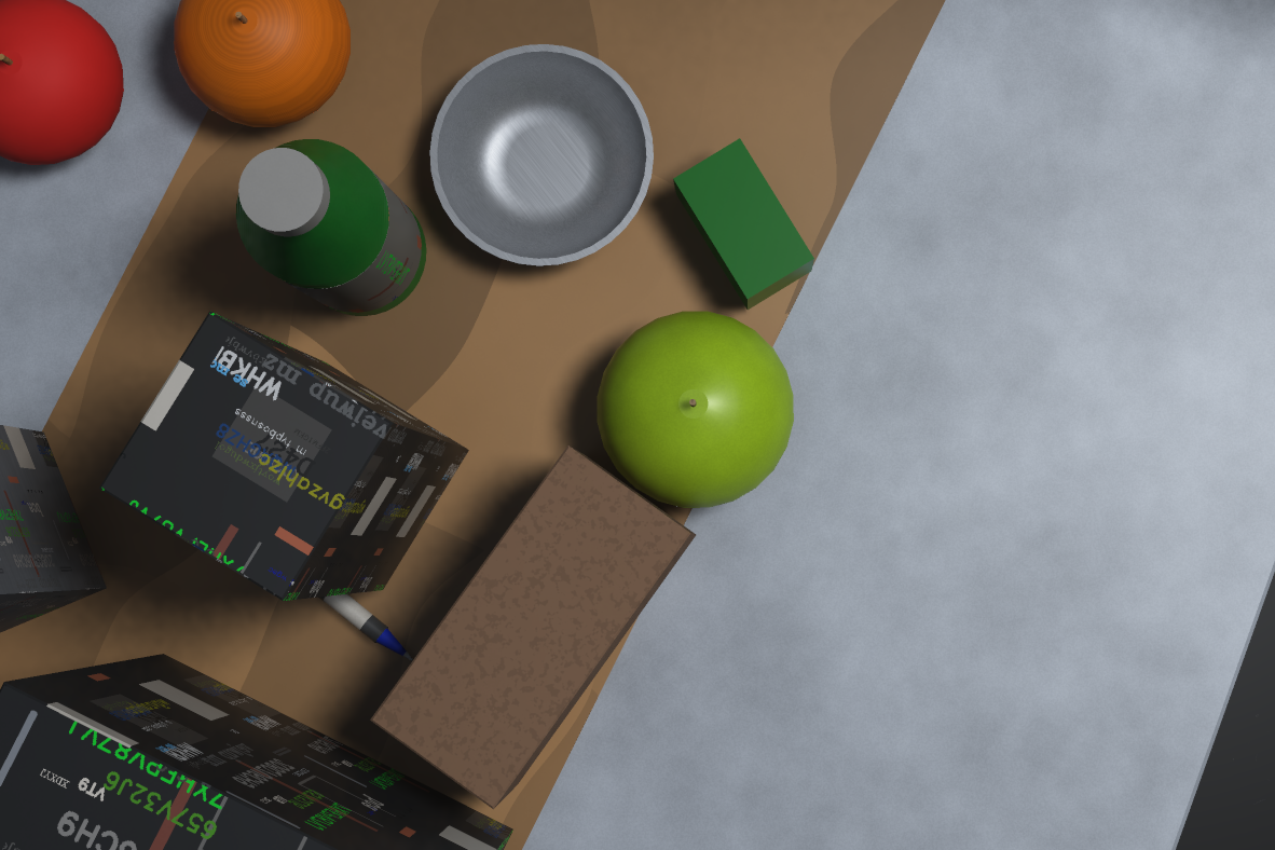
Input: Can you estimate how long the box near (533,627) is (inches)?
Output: 5.1 in
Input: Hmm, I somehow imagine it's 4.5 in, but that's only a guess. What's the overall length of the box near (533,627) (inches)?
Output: 5.1 in
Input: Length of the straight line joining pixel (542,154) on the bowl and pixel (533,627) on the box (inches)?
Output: 8.5 in
